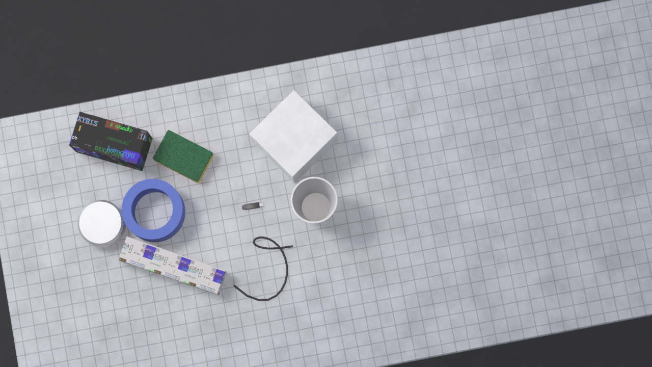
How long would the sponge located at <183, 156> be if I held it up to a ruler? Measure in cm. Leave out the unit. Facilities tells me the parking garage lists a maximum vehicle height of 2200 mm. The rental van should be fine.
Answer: 10
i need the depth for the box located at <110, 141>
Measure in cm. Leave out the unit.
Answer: 312
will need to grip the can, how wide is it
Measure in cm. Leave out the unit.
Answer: 8
